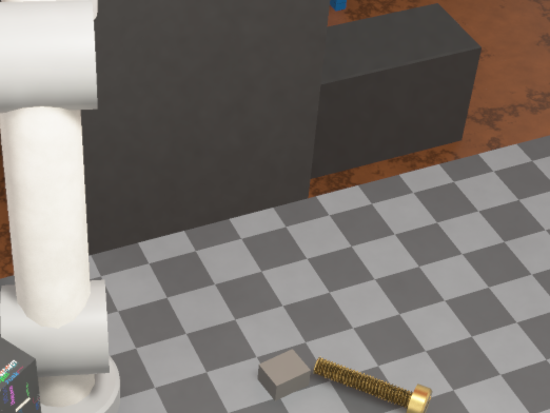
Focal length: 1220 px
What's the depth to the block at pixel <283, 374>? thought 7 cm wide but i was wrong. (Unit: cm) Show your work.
True size ≈ 5.0 cm
Opposite edges: (263, 384), (305, 363)
Size in the image = √((305 - 263)² + (384 - 363)²) = 47 px
Depth = focal length × true size / size in the image = 1220 × 5.0 / 47 = 129.8 cm
